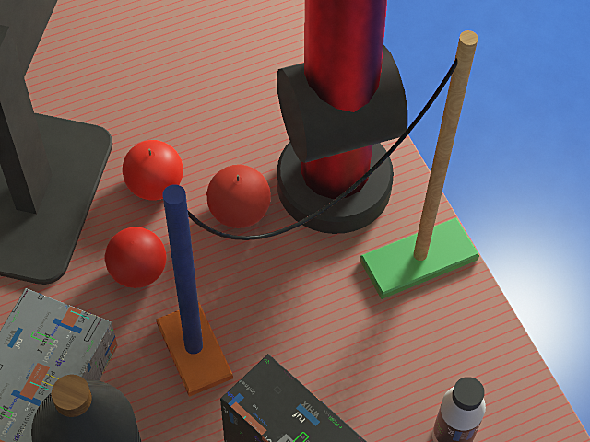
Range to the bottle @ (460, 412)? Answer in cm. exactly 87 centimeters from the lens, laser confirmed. 87
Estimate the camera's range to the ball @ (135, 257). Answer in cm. 96.3
